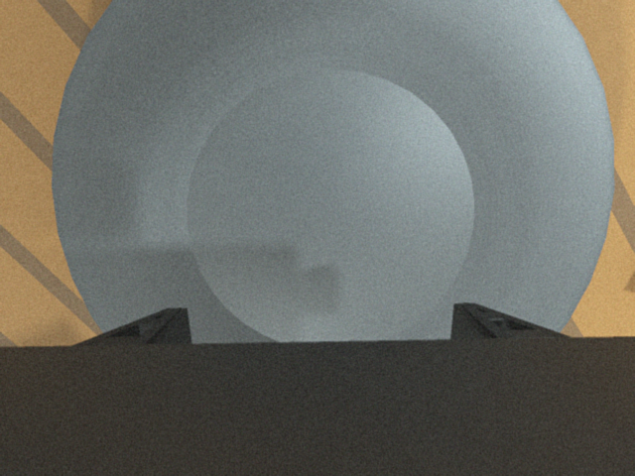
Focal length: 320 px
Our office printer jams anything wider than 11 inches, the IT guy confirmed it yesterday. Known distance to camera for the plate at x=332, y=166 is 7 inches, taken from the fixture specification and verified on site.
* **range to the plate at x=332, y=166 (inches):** 7
